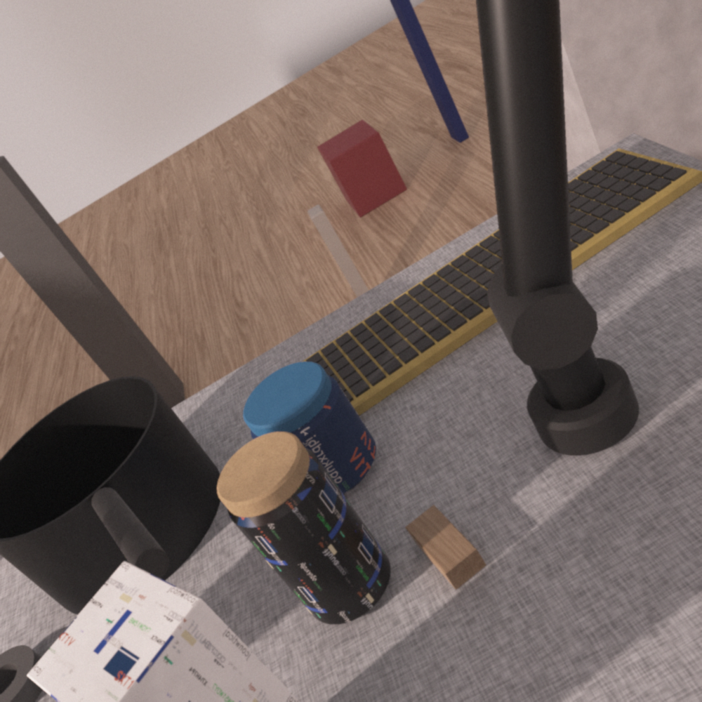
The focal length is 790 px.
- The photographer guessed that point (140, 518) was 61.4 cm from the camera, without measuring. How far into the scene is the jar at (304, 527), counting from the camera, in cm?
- It's about 51.8 cm away.
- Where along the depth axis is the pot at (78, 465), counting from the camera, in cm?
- I'd estimate 84 cm.
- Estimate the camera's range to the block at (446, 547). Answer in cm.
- The camera is 55.8 cm from the block at (446, 547).
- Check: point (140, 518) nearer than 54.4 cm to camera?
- no
